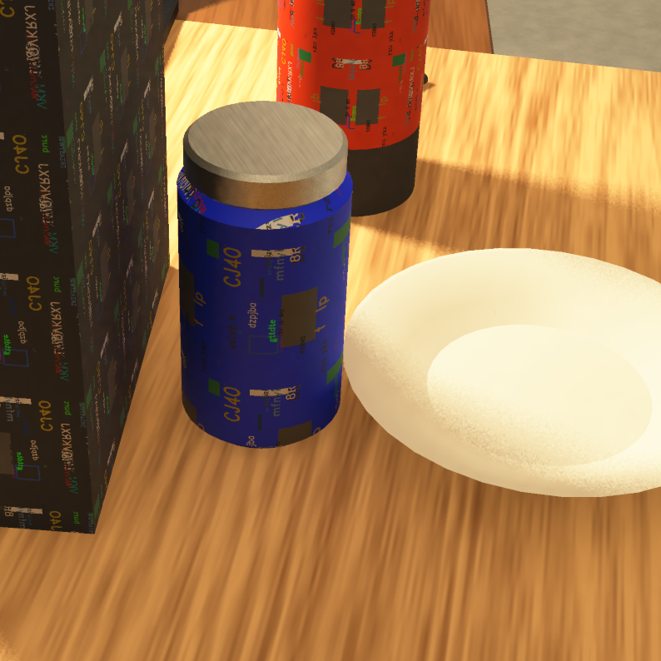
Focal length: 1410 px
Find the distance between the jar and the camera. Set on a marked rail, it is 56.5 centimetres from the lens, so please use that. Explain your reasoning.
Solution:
Distance from the camera: about 56.5 cm (from the question)
So the depth is 56.5 cm.
